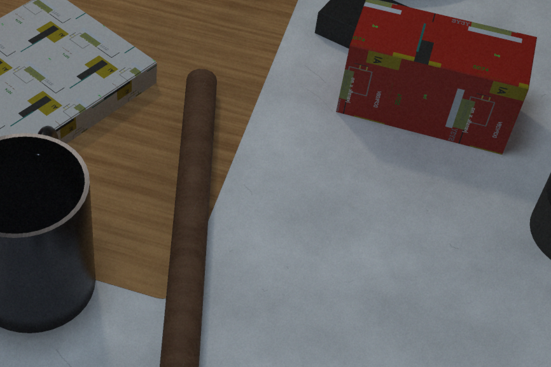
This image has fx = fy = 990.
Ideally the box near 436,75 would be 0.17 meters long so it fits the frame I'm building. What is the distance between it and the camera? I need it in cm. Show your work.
Actual span ~ 13.4 cm
Edge pixels: (347, 55), (525, 97)
Apparent span = sqrt((525 - 347)**2 + (97 - 55)**2) = 183 px
Depth = focal length * actual span / apparent span = 990 * 13.4 / 183 = 72.5 cm
